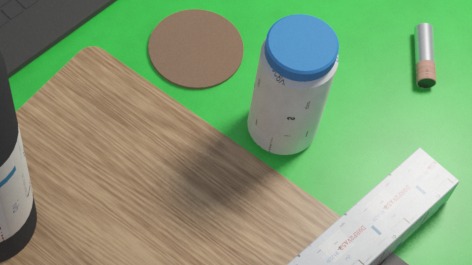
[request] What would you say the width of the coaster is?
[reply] Edge to edge, the coaster spans 93 mm.
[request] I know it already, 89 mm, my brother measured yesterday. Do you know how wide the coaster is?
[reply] Measured across, the coaster comes to 89 mm.
